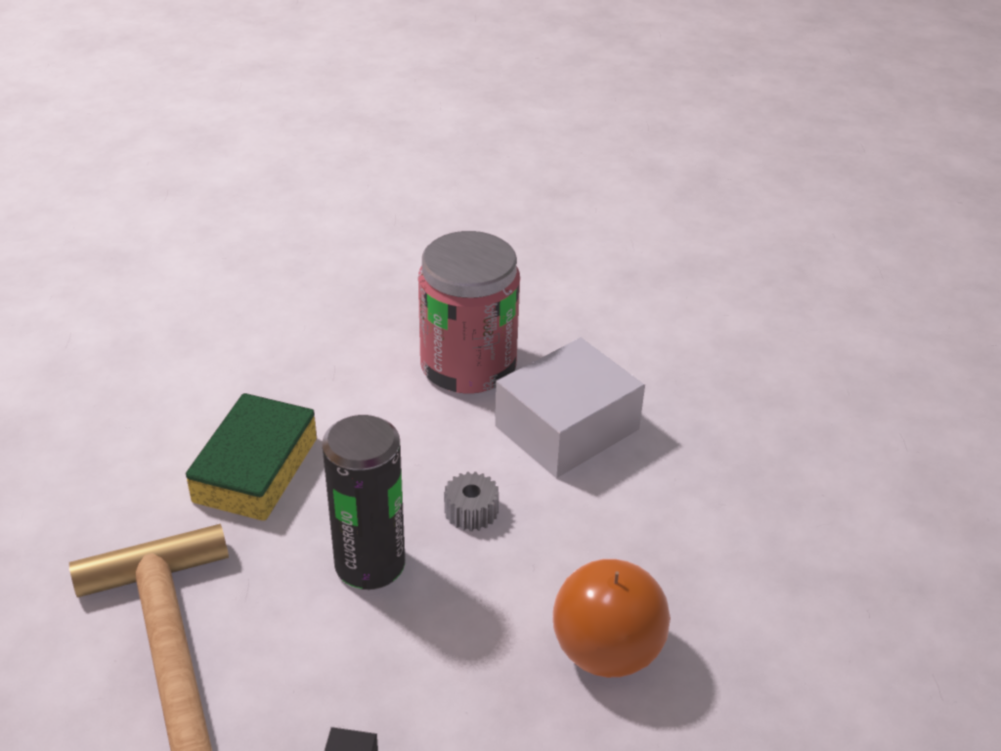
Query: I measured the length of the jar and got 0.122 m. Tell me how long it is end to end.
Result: It's 0.122 m, as stated.
